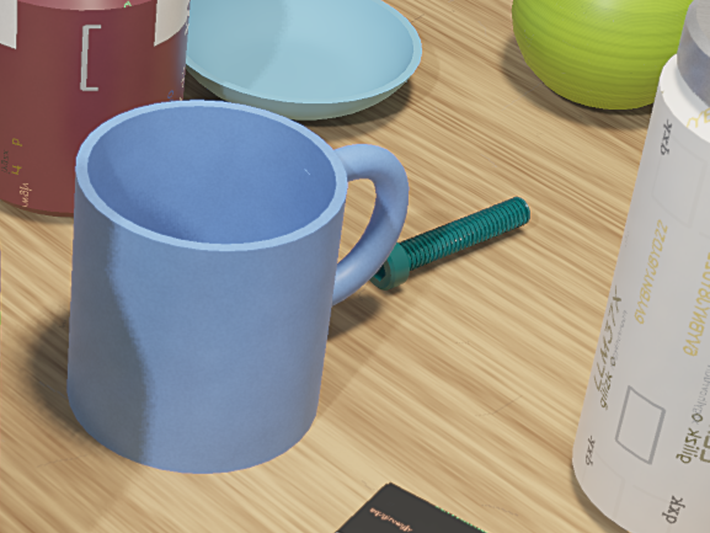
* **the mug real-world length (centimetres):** 10.4
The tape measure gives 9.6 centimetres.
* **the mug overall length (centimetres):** 9.6
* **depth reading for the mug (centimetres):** 48.4
